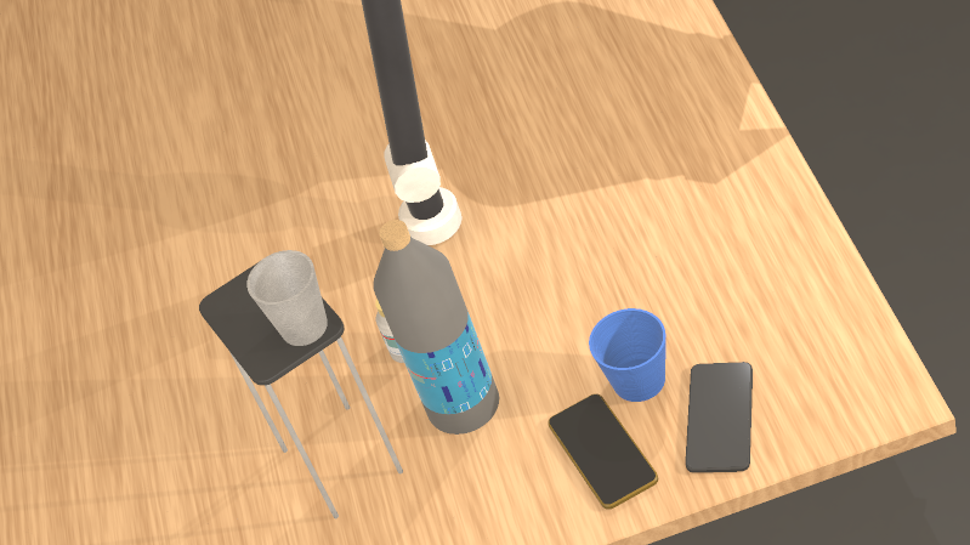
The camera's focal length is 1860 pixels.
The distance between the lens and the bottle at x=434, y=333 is 202 cm.
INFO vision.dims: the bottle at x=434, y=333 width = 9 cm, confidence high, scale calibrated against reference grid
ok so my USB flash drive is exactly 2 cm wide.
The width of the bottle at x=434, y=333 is 9 cm.
